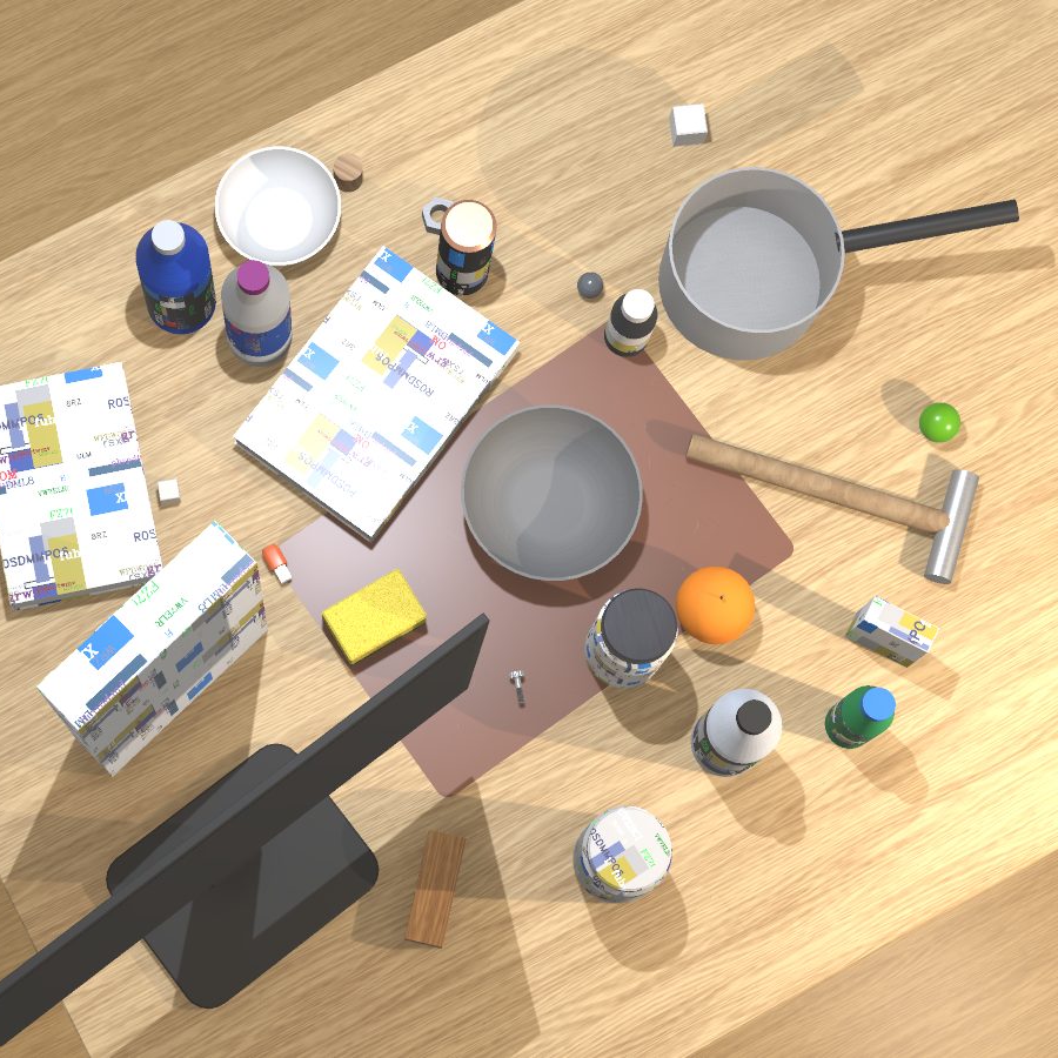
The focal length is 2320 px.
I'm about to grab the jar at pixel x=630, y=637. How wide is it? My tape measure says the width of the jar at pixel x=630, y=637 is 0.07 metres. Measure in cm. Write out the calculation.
Physical size = 7.0 cm (as stated)
Answer: 7.0 cm
